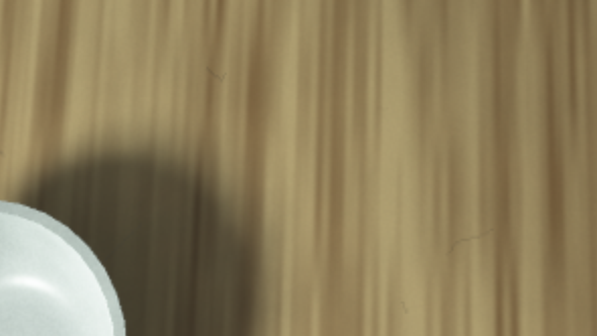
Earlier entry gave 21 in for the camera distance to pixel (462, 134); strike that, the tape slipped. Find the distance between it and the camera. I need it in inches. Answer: 9.5 in.
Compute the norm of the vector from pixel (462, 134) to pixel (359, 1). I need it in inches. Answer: 1.9 in.
